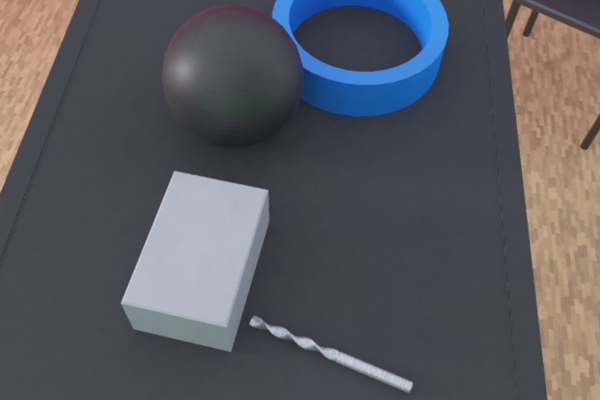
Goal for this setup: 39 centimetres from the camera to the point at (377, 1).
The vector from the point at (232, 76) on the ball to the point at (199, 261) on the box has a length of 7.9 centimetres.
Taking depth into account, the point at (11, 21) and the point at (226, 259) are 255.2 centimetres apart.
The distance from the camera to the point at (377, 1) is 38.6 centimetres.
